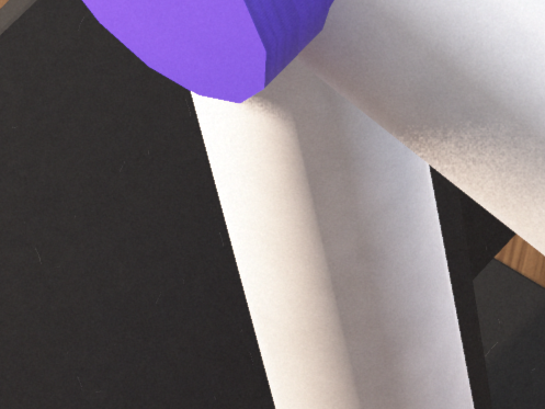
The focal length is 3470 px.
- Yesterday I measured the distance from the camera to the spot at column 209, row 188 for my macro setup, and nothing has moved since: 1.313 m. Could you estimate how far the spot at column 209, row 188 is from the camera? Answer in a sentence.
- The z-distance from the camera to the spot at column 209, row 188 is 1.313 m.
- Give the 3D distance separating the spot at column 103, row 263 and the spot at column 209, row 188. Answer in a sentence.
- The straight-line distance between the spot at column 103, row 263 and the spot at column 209, row 188 is 0.059 m.
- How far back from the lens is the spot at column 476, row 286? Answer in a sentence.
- The distance between the lens and the spot at column 476, row 286 is 1.623 m.
